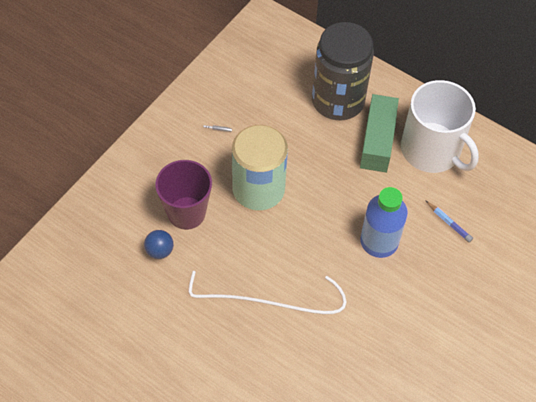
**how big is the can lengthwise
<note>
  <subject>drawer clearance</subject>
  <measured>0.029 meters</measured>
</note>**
0.12 meters

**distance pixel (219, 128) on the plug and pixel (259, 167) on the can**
0.18 meters

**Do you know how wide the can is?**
0.07 meters

